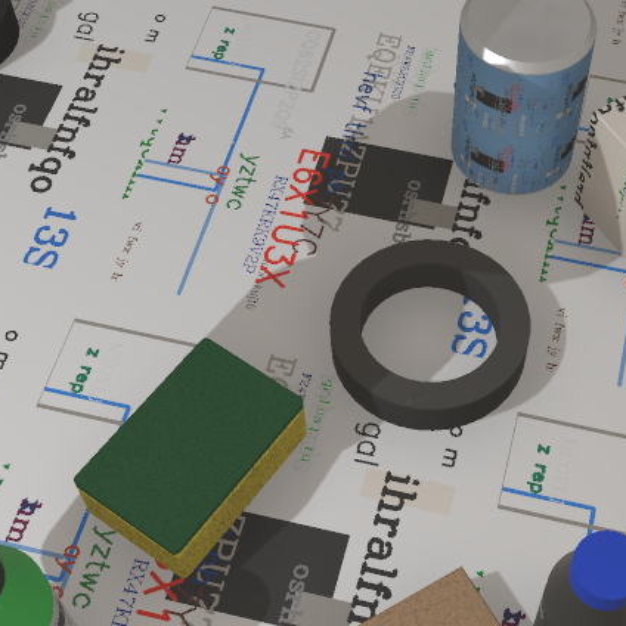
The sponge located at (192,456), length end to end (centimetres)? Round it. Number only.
11

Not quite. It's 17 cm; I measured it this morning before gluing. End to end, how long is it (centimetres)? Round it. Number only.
17

